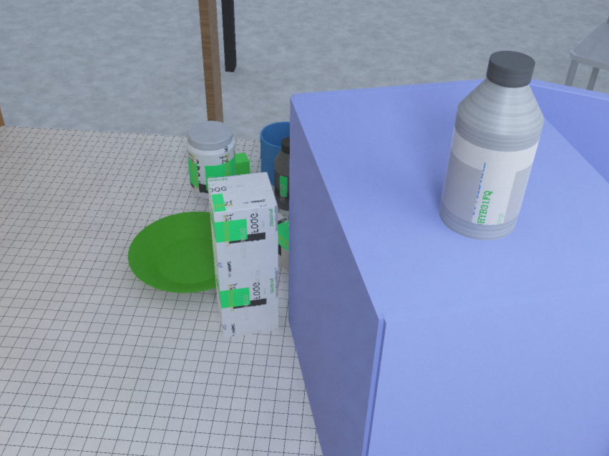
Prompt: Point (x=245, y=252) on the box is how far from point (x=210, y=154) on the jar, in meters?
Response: Approximately 0.296 meters.

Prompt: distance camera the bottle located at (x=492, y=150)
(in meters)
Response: Approximately 0.461 meters.

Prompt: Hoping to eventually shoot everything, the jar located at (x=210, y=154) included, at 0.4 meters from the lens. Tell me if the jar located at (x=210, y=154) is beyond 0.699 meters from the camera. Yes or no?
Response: Yes.

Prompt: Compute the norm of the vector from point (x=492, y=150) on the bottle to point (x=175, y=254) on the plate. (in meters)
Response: Approximately 0.614 meters.

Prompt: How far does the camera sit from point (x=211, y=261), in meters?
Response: Approximately 0.968 meters.

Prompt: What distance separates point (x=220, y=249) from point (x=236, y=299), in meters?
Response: Approximately 0.086 meters.

